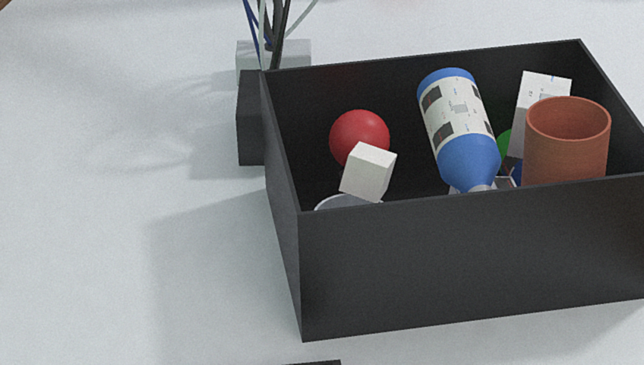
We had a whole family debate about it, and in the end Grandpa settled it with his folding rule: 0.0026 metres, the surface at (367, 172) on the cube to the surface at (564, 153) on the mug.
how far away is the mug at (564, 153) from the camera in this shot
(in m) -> 1.35 metres.
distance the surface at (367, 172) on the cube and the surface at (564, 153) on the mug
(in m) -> That 0.0026 metres doesn't fit this picture. I'd estimate 0.21 metres.
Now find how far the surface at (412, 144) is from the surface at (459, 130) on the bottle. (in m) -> roughly 0.21 metres
